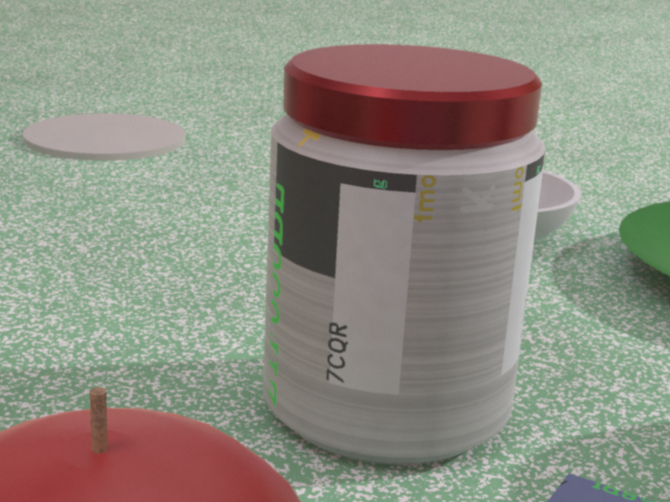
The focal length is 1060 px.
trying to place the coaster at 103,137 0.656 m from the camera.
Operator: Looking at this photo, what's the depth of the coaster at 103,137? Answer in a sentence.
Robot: The coaster at 103,137 sits about 0.601 m away.
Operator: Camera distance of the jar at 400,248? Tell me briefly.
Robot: Roughly 0.272 m.
